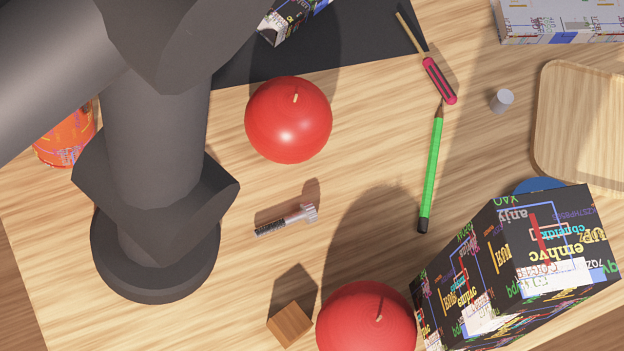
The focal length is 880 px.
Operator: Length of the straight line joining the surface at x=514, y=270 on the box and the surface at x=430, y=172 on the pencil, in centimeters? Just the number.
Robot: 24.3
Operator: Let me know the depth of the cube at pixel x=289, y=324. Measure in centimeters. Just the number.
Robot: 68.9
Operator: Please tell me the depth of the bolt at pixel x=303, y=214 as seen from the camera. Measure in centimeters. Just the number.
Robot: 74.1
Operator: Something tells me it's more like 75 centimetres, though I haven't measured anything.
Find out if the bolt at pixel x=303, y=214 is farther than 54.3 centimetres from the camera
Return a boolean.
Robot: True
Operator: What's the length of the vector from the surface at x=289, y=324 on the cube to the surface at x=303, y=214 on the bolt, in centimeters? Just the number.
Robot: 9.9
